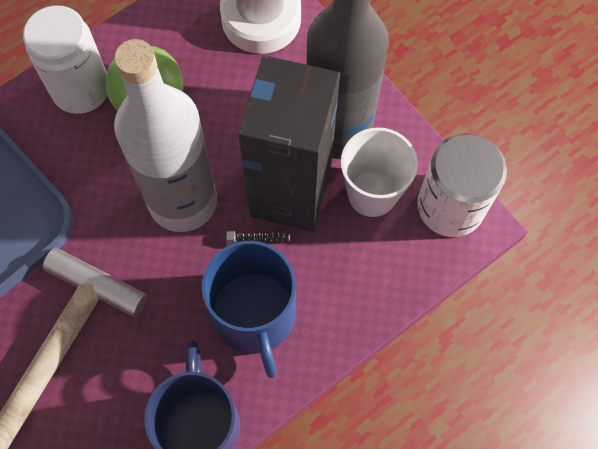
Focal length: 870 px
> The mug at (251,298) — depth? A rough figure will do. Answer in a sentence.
The mug at (251,298) has a depth from the camera of 36in.
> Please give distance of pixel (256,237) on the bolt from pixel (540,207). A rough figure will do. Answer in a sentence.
The segment joining pixel (256,237) on the bolt and pixel (540,207) has a length of 45in.
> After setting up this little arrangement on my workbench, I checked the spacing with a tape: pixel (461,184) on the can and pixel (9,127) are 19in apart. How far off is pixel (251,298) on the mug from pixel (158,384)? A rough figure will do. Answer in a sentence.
The 3D distance between pixel (251,298) on the mug and pixel (158,384) comes to 5in.
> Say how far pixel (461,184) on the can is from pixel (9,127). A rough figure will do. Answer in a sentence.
The Euclidean distance from pixel (461,184) on the can to pixel (9,127) measures 19in.
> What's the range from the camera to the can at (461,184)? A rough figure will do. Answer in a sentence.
The camera sees the can at (461,184) at a depth of 32in.
